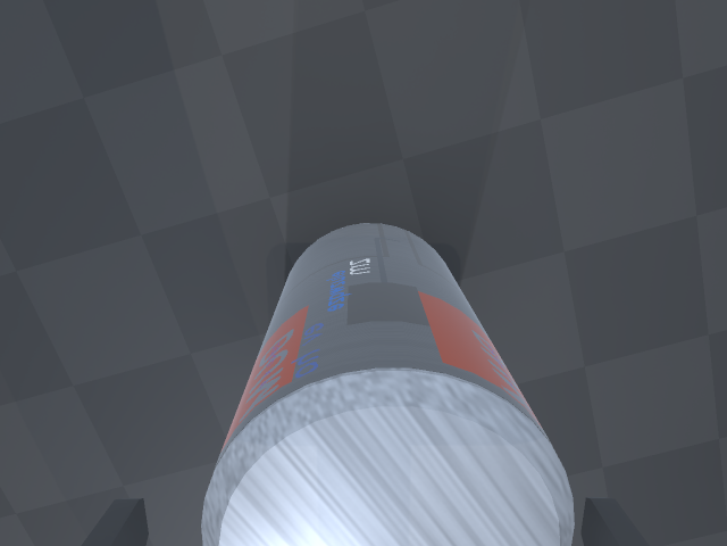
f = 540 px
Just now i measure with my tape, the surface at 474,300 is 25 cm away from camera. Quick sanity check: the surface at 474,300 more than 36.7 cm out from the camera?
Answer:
No.
